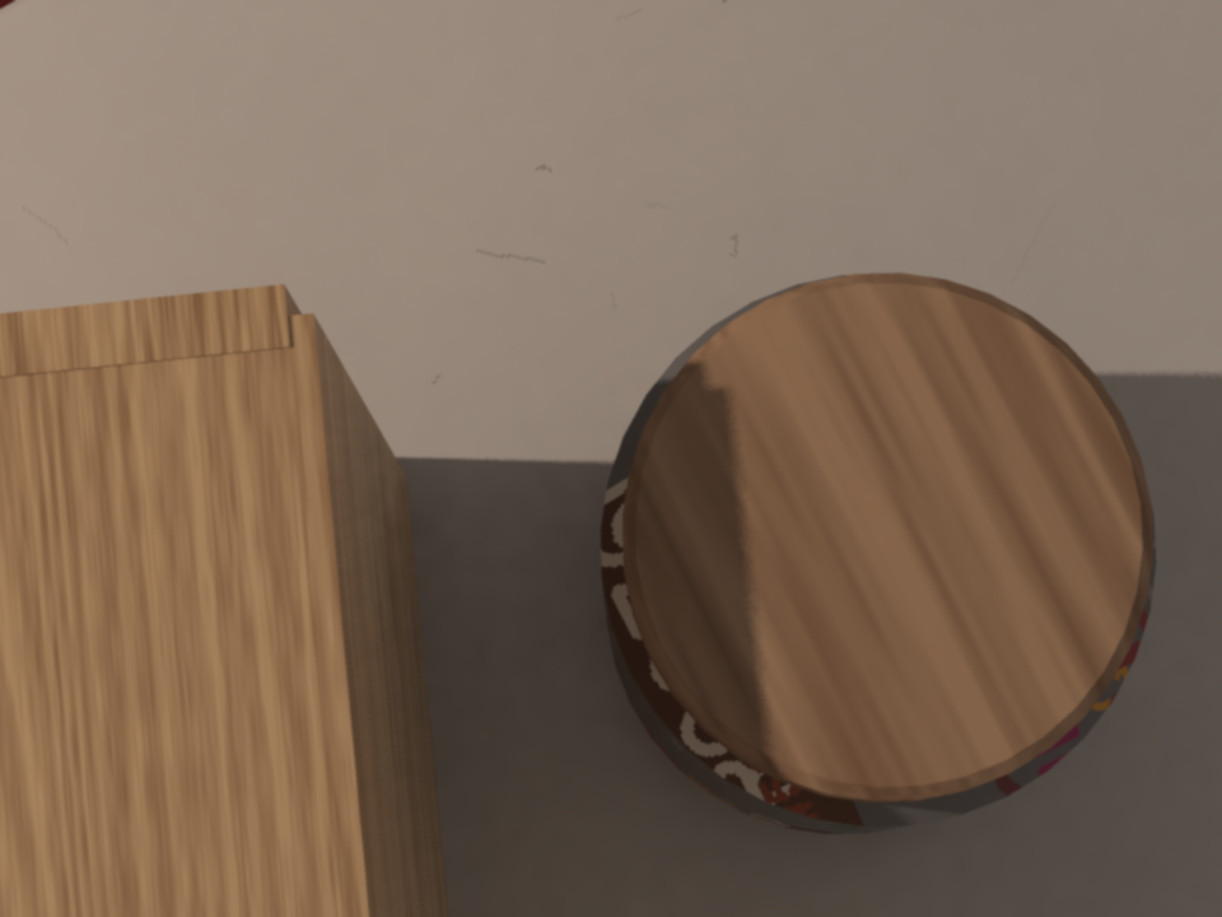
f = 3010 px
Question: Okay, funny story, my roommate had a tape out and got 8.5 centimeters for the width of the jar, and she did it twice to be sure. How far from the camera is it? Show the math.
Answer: True span = 8.5 cm (as stated)
Edges: (605, 604), (1148, 496)
Apparent span = √((1148 − 605)² + (604 − 496)²) = 554 px
Distance from the camera = focal length × true span ÷ apparent span = 3010 × 8.5 ÷ 554 = 46.2 cm
